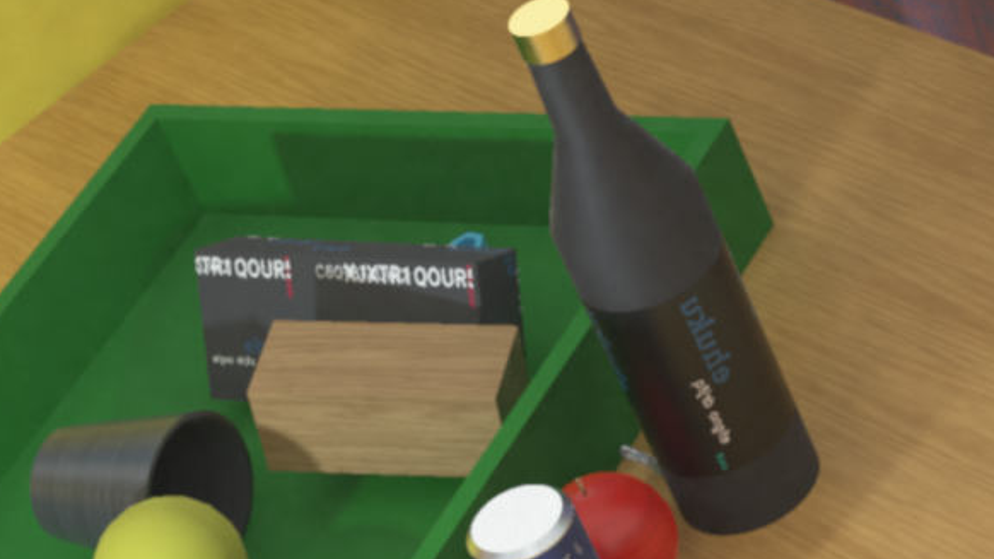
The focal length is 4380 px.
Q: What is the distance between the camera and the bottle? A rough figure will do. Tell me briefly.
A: Around 2.1 m.
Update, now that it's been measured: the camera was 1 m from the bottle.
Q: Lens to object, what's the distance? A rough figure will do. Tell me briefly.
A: According to the information above, 1 m.
